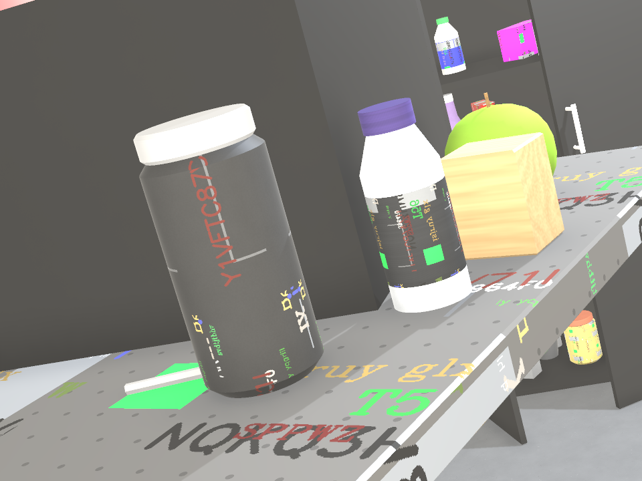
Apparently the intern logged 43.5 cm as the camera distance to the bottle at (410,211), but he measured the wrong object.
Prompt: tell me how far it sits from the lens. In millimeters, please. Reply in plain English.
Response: The range from the camera to the bottle at (410,211) is 568 millimeters.

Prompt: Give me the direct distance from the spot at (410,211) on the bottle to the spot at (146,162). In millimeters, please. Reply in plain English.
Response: A string stretched from the spot at (410,211) on the bottle to the spot at (146,162) would measure 148 millimeters.

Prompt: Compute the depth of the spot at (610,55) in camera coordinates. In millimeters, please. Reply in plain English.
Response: The spot at (610,55) is at a depth of 2268 millimeters.

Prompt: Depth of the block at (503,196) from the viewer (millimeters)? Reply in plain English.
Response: The camera sees the block at (503,196) at a depth of 626 millimeters.

